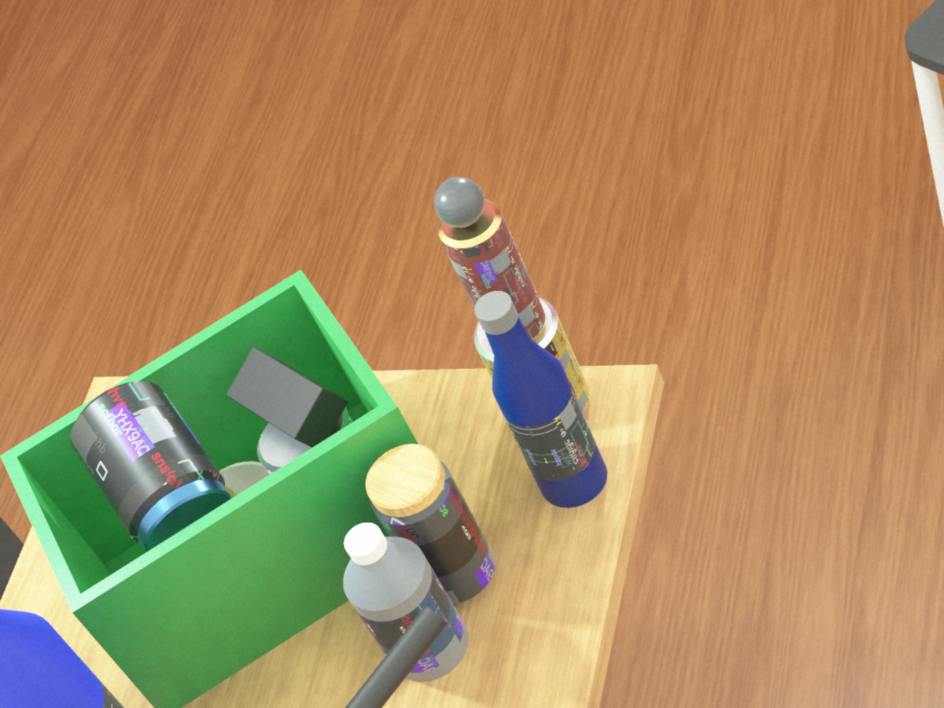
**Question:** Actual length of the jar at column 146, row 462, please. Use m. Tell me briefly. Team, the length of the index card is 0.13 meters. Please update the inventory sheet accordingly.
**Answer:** Along its longest axis, the jar at column 146, row 462 measures 0.13 metres.

